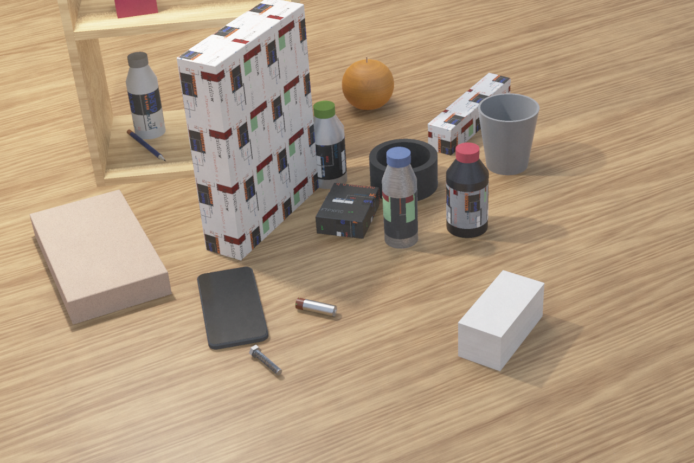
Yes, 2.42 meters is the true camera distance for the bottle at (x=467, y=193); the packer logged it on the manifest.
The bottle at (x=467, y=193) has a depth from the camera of 2.42 meters.
